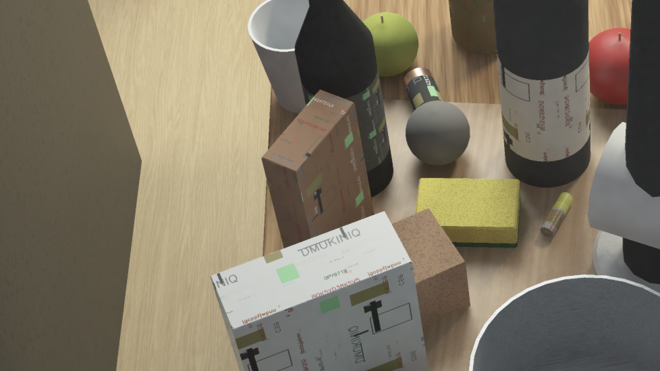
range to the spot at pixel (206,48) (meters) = 2.7
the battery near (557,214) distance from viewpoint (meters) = 1.53
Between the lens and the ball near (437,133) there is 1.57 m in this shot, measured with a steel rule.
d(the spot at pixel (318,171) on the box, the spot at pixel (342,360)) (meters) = 0.19
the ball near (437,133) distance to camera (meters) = 1.57
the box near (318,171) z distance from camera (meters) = 1.43
